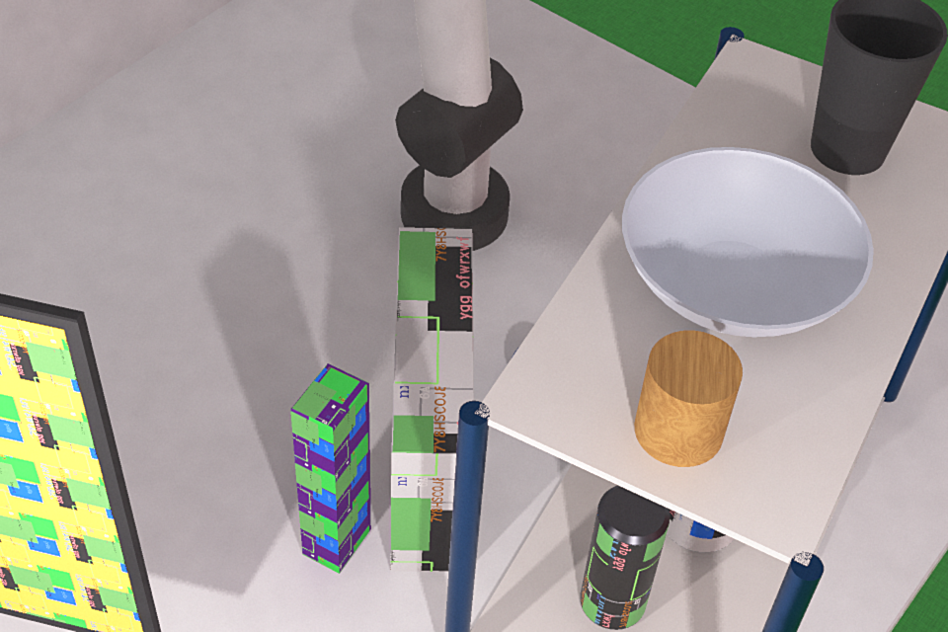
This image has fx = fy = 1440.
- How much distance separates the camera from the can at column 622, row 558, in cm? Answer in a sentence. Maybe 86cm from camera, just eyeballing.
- The distance from the camera to the can at column 622, row 558 is 105.1cm.
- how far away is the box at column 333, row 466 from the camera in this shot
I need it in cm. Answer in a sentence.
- The camera sees the box at column 333, row 466 at a depth of 104.8cm.
